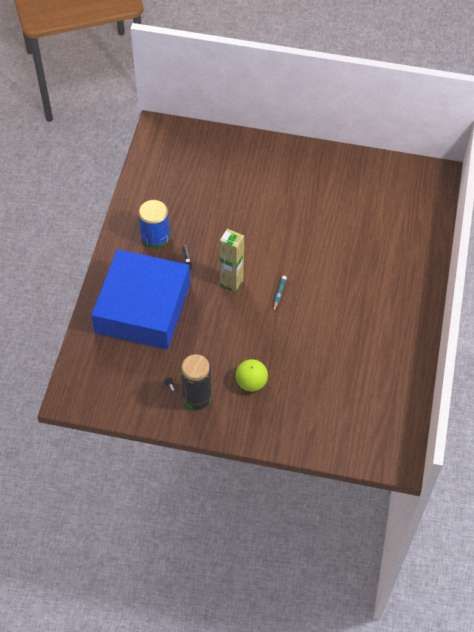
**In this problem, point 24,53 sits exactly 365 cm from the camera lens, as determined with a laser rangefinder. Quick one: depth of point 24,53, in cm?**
The camera is 365 centimetres from point 24,53.

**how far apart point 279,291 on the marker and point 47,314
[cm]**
I get 108 centimetres.

